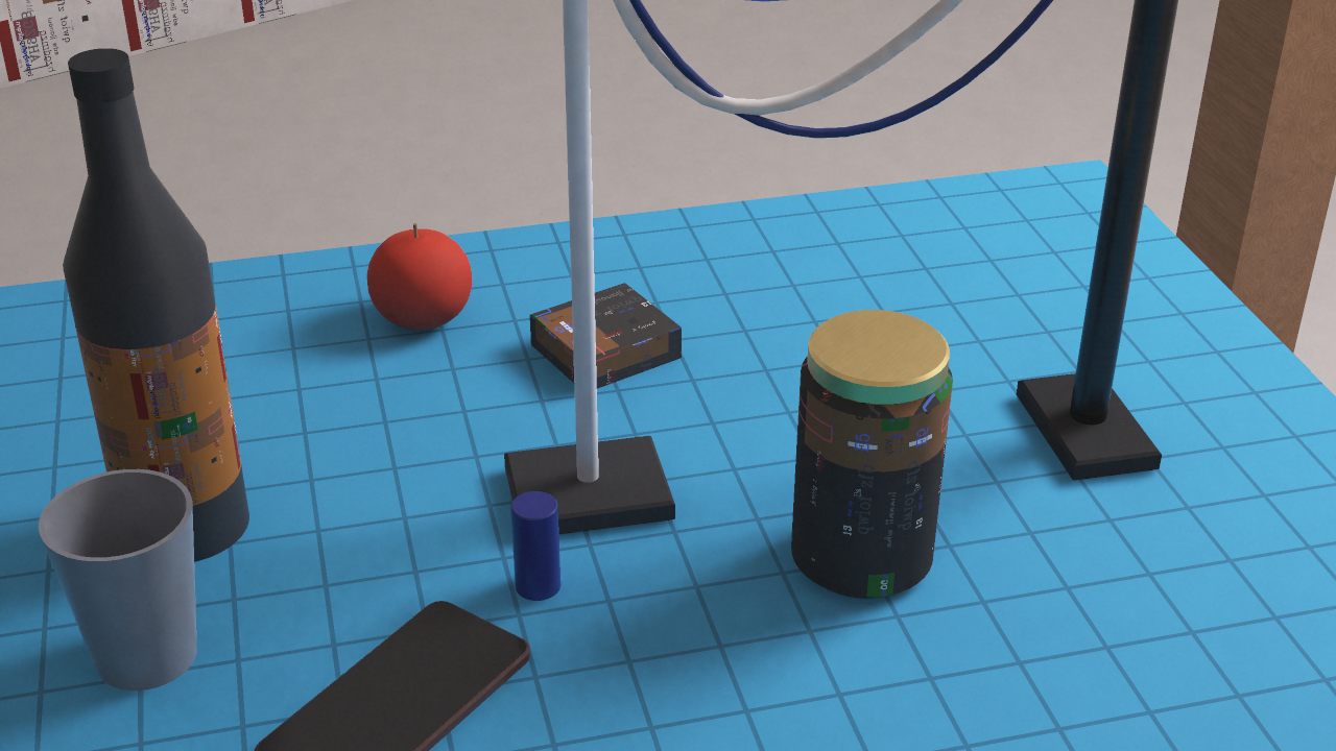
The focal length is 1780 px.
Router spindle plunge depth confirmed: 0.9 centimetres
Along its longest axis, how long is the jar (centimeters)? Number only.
16.3
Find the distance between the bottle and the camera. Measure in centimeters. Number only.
94.8
